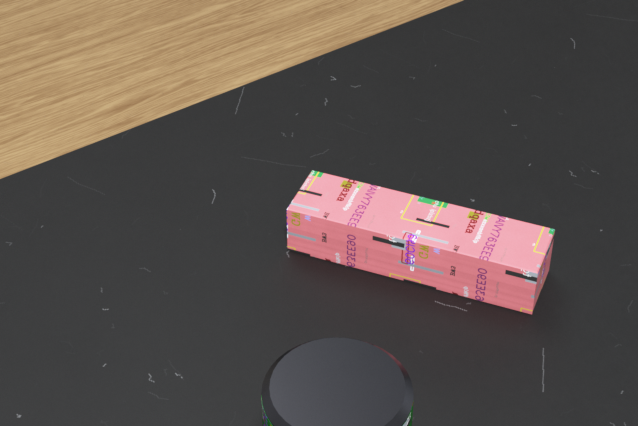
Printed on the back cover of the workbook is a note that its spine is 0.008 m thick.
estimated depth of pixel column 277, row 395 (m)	0.62
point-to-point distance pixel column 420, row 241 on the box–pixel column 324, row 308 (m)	0.075
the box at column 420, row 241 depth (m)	0.816
